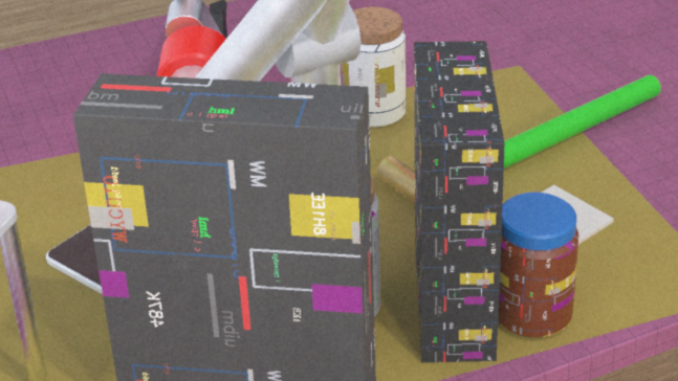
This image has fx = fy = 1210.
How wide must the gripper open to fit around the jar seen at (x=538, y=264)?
Close to 6 cm.

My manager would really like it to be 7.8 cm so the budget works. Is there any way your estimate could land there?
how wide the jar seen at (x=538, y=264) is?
Probably around 6 cm.

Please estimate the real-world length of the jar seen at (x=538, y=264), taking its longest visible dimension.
Probably 11.9 cm.

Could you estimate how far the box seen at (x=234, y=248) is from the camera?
Maybe 83.2 cm.

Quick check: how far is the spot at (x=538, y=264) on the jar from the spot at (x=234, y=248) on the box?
I get 25.6 cm.

